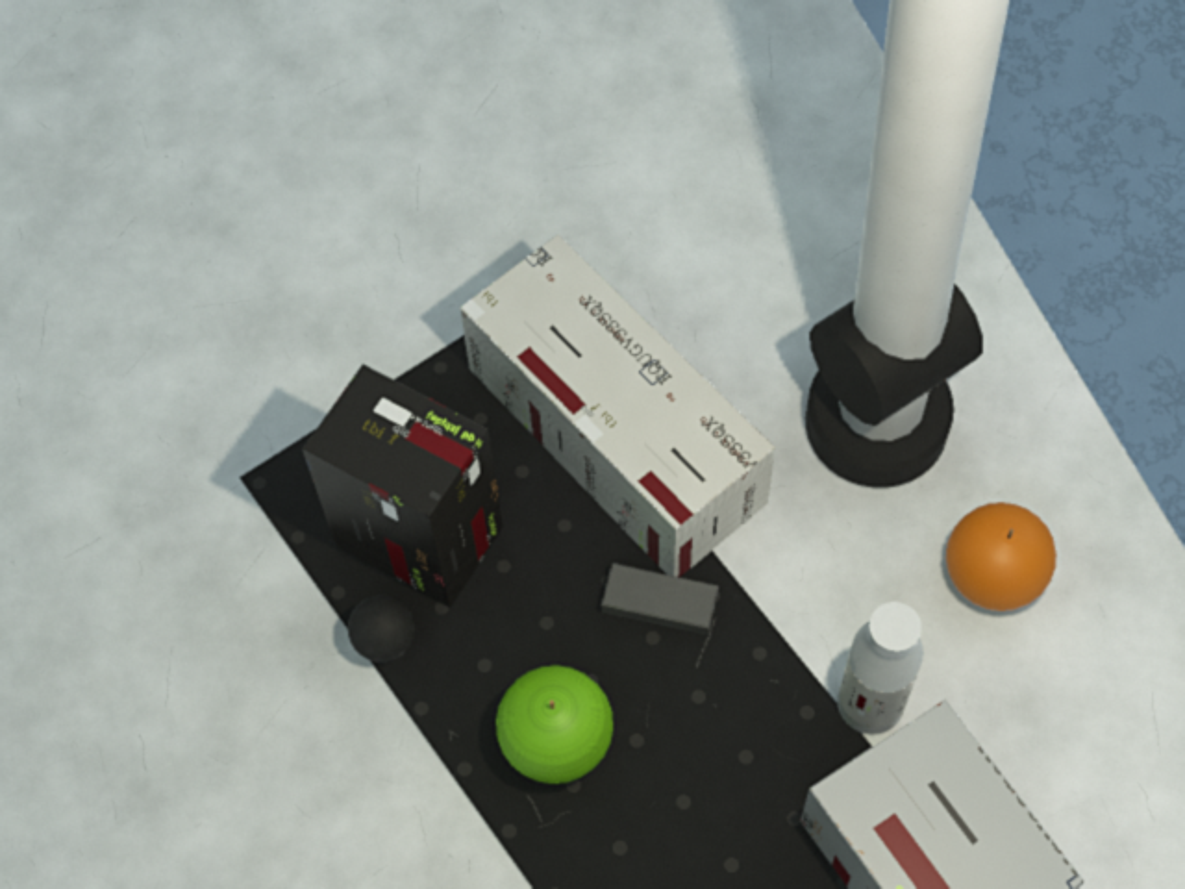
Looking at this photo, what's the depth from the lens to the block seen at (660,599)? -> 131.8 centimetres
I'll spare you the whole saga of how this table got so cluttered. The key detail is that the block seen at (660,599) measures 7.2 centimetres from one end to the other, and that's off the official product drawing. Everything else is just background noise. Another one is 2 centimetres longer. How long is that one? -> 9.2 centimetres
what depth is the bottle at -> 119.2 centimetres
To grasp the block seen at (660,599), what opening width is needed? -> 3.3 centimetres
